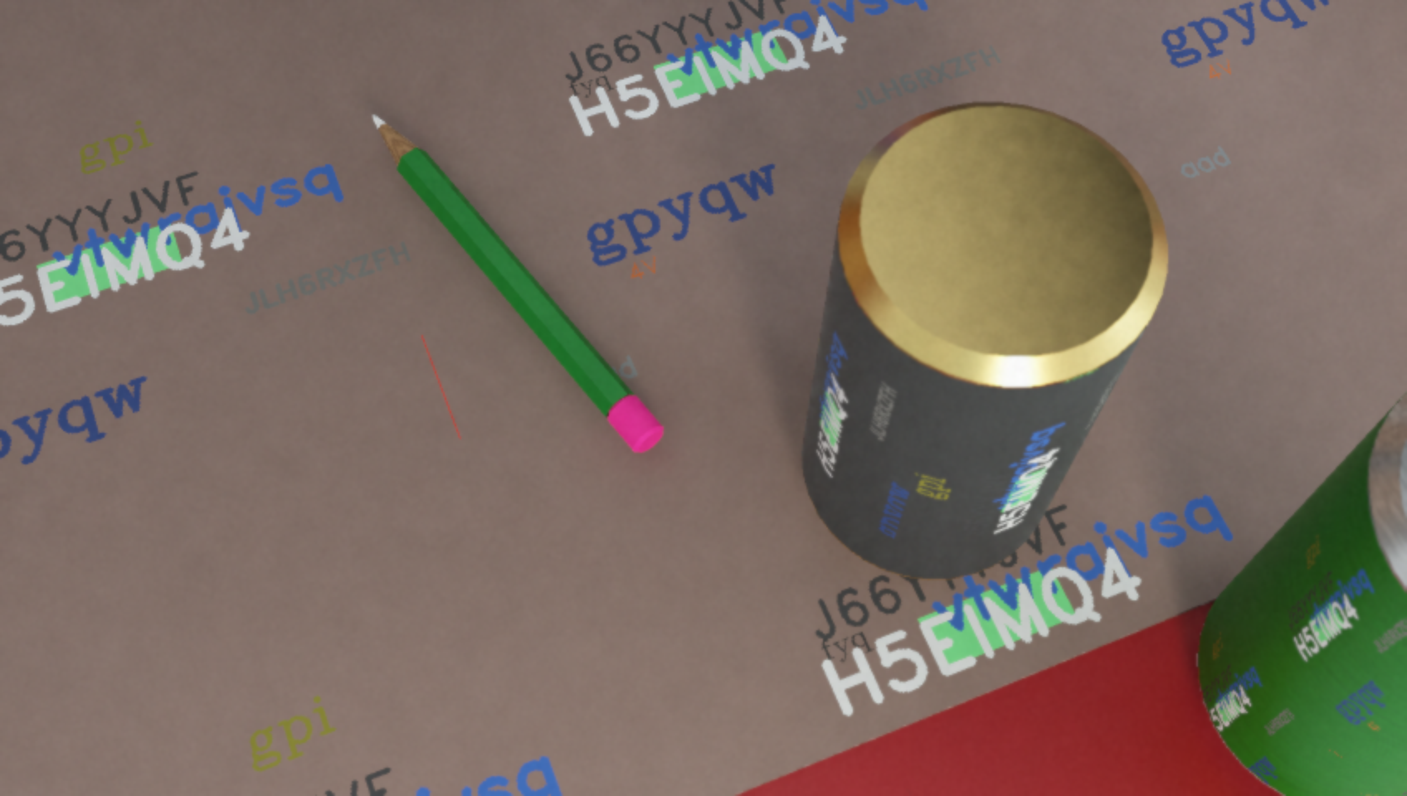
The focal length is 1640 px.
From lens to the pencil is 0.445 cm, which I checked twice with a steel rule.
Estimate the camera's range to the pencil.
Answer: 0.445 cm can't be right. It looks like about 0.445 meters.
